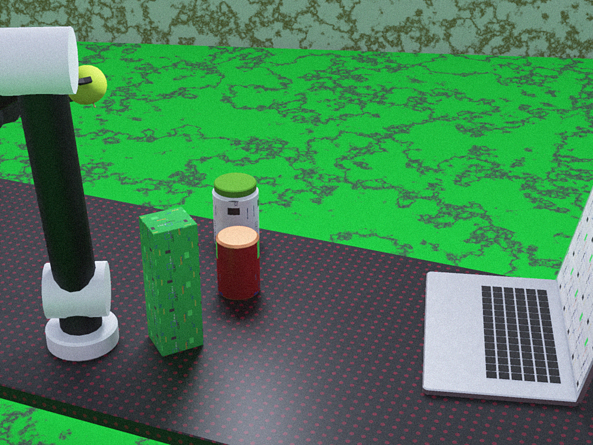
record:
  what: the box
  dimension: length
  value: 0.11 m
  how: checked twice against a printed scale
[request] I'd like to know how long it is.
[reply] 0.11 m.
